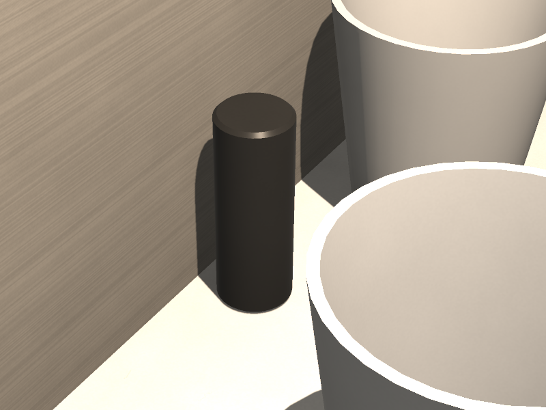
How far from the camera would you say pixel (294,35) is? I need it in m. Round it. 0.4m
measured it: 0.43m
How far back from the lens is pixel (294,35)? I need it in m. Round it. 0.43m
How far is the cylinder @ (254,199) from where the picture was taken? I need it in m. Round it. 0.38m
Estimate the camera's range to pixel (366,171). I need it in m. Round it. 0.42m
